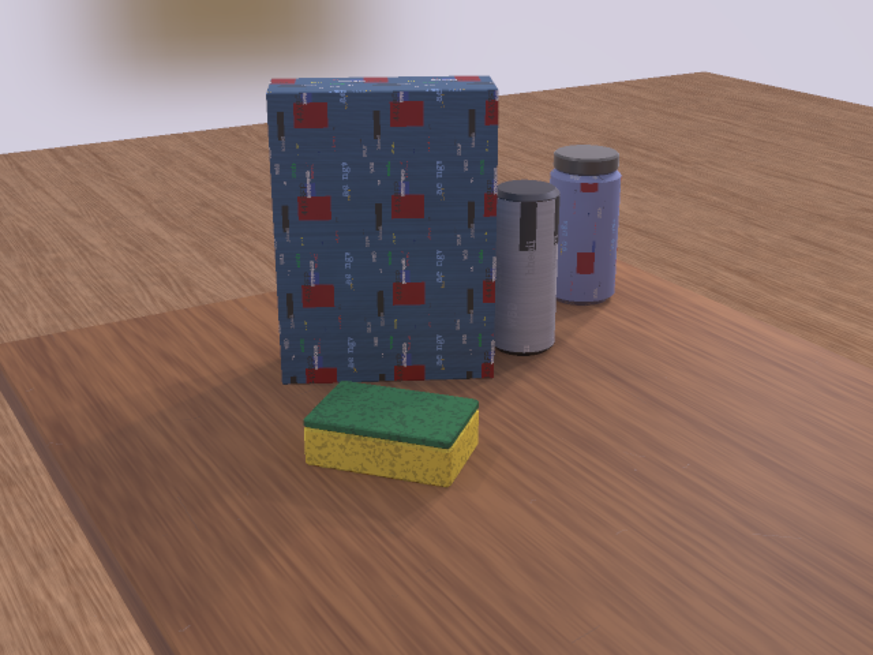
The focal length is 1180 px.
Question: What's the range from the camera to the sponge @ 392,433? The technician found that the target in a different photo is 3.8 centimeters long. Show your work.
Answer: Real size ≈ 11.6 cm
Edge pixels: (304, 421), (476, 445)
Size in pixels = √((476 - 304)² + (445 - 421)²) = 174 px
Distance from the camera = focal length · real size / size in pixels = 1180 · 11.6 / 174 = 78.7 cm
